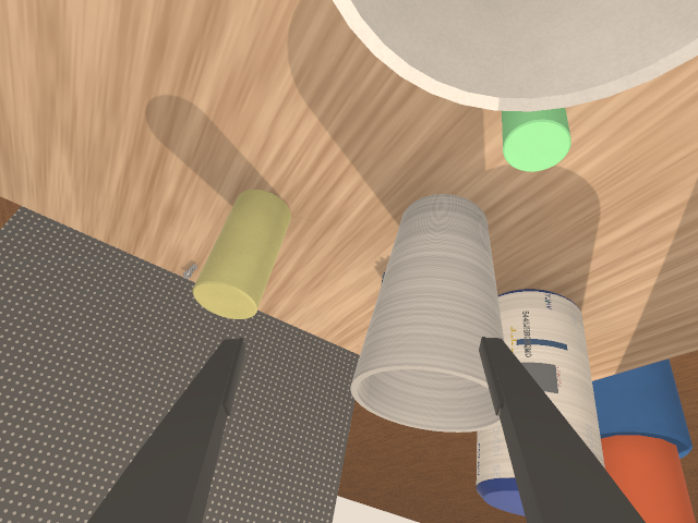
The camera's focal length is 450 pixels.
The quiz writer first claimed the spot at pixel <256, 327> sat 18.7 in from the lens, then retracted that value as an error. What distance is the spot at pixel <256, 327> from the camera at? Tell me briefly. The camera is 28.9 in from the spot at pixel <256, 327>.
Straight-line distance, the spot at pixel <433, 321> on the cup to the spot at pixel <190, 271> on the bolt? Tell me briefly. roughly 8.8 in
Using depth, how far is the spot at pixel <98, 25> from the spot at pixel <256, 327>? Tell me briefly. I'd say 22.6 in.
